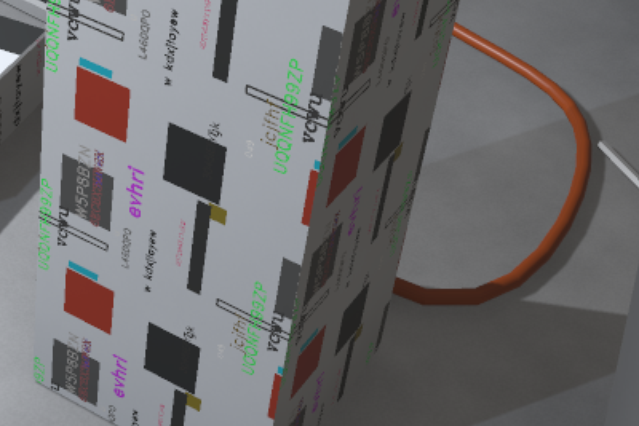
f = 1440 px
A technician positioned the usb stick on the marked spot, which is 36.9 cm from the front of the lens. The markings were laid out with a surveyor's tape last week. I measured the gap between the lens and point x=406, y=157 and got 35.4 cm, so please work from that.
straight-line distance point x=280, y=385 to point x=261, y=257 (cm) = 3.5
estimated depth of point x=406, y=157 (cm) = 35.4
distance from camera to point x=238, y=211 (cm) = 31.4
